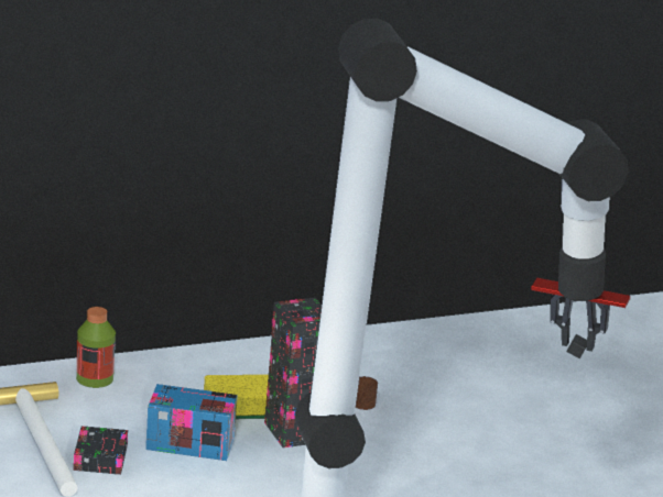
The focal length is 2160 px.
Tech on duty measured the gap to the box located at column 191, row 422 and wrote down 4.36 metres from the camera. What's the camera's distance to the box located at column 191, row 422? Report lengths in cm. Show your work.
Distance ≈ 436.0 cm, as given
So the depth is 436.0 cm.
